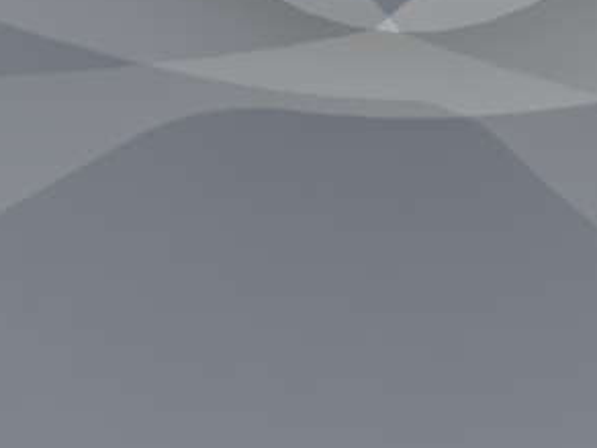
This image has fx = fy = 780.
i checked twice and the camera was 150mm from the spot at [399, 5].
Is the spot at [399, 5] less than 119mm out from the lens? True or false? False.
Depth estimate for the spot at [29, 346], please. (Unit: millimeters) It's 60mm away.
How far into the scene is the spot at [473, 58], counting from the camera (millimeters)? 133mm.
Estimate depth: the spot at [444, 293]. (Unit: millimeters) Depth: 76mm.
